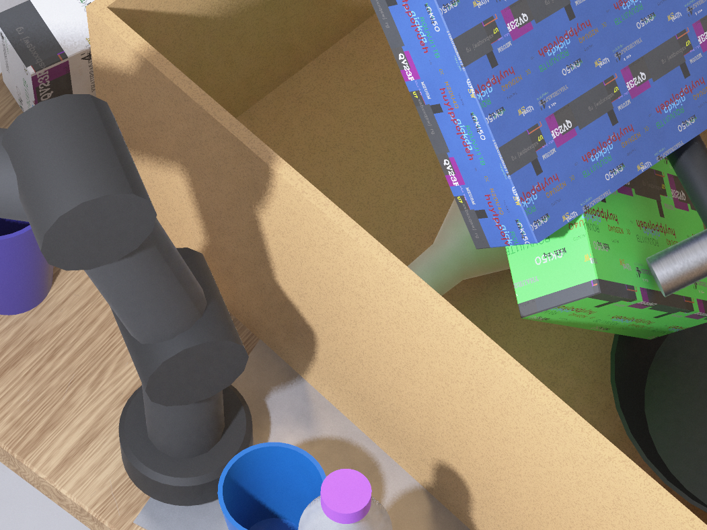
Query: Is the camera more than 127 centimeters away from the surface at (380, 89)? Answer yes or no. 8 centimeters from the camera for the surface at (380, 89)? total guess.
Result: Yes
